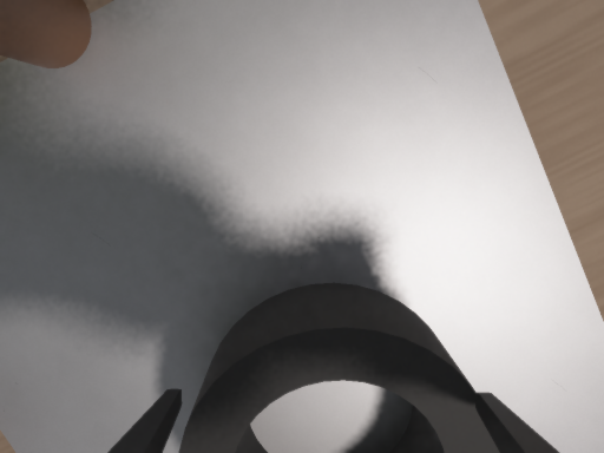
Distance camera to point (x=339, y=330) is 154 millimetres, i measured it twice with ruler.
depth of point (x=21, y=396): 211 millimetres.
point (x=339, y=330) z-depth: 154 millimetres.
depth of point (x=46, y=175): 192 millimetres.
